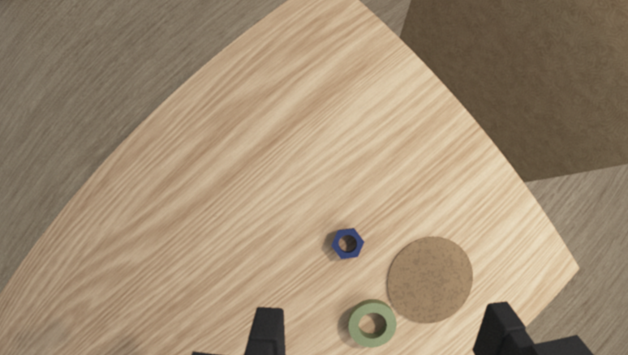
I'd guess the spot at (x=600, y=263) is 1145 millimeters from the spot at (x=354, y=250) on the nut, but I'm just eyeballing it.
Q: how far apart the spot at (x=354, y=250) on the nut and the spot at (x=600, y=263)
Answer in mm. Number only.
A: 1542
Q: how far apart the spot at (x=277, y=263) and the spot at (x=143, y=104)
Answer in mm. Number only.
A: 1325
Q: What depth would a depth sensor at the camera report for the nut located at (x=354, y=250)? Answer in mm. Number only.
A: 373
